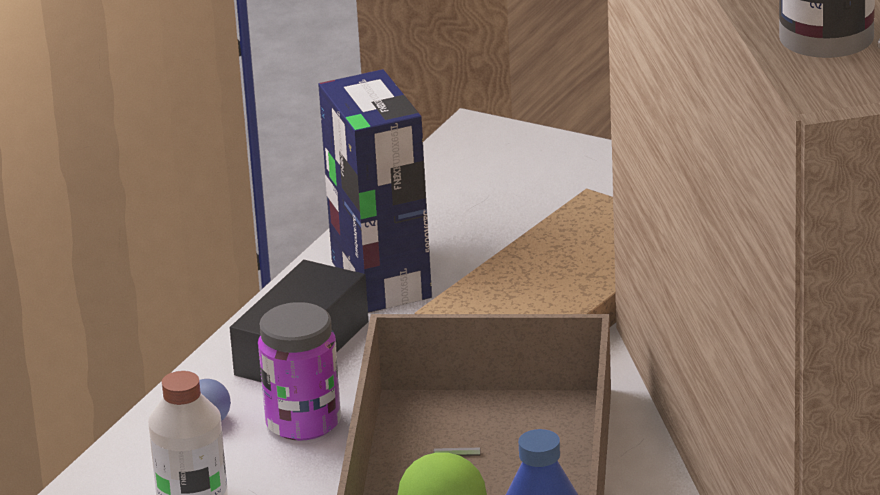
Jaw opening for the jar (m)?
About 0.06m
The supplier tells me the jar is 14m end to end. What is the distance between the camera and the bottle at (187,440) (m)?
About 2.67m
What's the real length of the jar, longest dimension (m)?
About 0.11m, going by the photo. Is 14m a typo?
